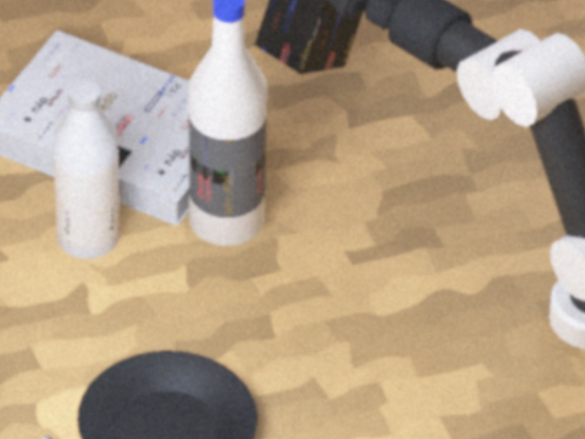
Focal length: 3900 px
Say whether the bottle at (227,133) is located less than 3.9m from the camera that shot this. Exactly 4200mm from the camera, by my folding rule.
No
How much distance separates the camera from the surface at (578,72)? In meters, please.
About 4.1m
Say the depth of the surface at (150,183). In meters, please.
About 4.34m
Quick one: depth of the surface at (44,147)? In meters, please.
About 4.37m
